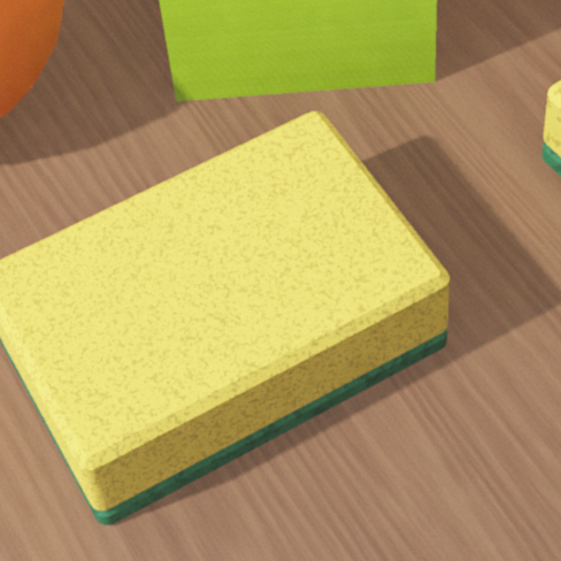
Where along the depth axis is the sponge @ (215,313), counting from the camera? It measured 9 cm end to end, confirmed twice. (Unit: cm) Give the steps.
True size = 9.0 cm (given)
Edge pixels: (33, 404), (398, 209)
Apparent size = √((398 − 33)² + (404 − 209)²) = 414 px
Focal length ≈ 1640 px
Depth = focal length × true size ÷ apparent size = 1640 × 9.0 ÷ 414 = 35.7 cm
